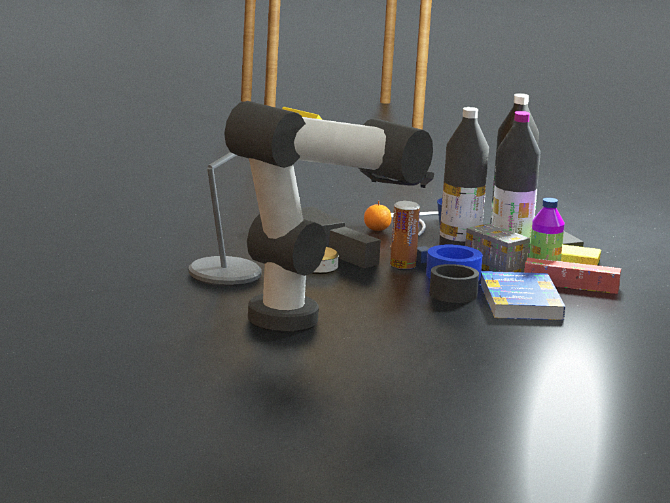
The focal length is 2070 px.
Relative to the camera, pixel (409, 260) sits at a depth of 420 cm.
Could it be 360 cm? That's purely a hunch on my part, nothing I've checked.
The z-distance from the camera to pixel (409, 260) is 420 cm.
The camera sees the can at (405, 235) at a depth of 418 cm.
